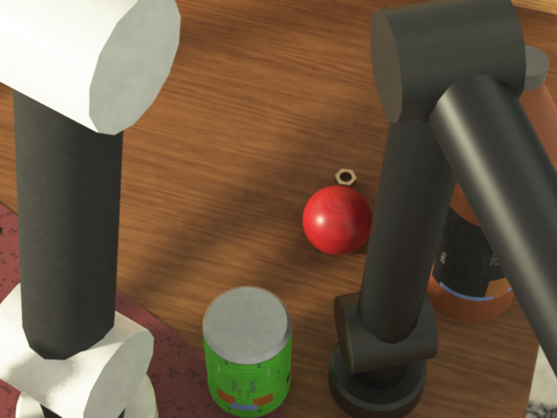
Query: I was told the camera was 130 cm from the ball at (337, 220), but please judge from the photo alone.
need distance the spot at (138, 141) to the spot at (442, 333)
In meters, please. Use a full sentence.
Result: The 3D distance between the spot at (138, 141) and the spot at (442, 333) comes to 0.375 meters.
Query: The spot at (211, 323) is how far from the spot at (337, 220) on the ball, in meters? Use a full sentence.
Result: As the crow flies, the spot at (337, 220) on the ball to the spot at (211, 323) is 0.185 meters.
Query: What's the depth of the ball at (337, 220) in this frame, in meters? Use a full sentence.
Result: The camera sees the ball at (337, 220) at a depth of 1.063 meters.
